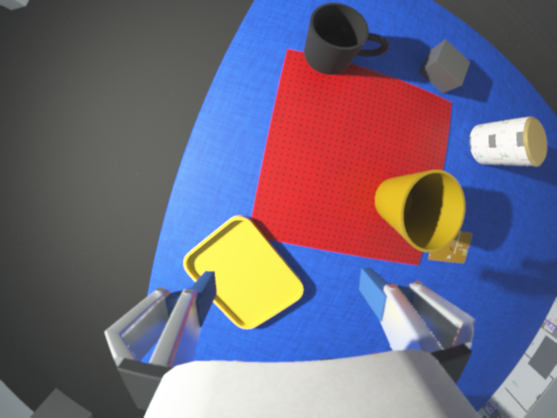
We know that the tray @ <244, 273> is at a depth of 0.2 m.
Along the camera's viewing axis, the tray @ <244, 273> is 0.2 m out.
